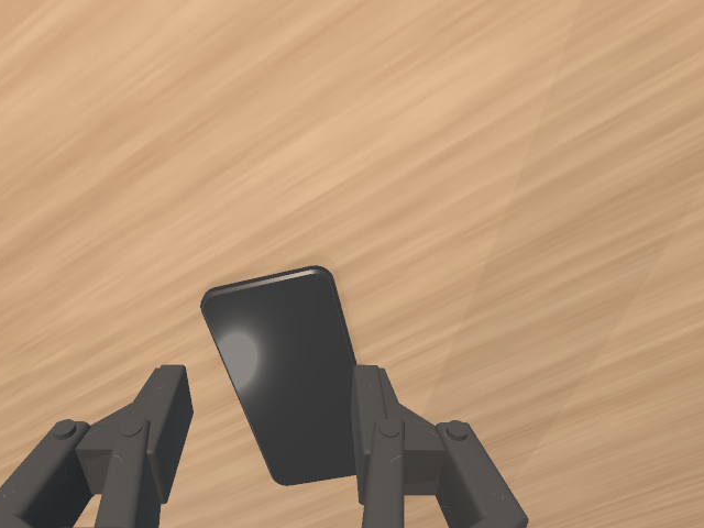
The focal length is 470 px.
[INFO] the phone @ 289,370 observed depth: 0.27 meters
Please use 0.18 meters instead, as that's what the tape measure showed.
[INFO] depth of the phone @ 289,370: 0.18 meters
